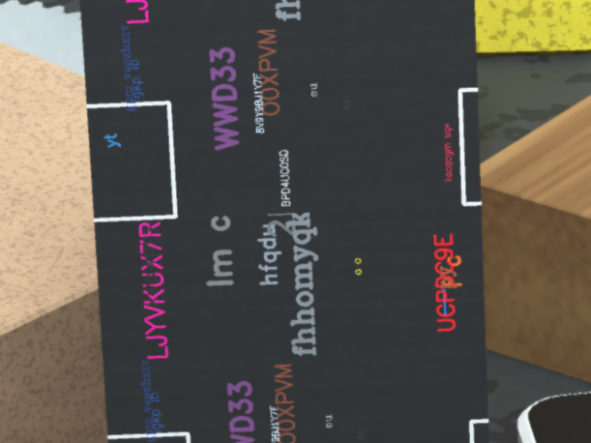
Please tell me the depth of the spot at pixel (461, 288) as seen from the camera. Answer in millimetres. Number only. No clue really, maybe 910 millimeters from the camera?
1060
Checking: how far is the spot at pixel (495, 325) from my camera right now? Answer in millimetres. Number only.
1242
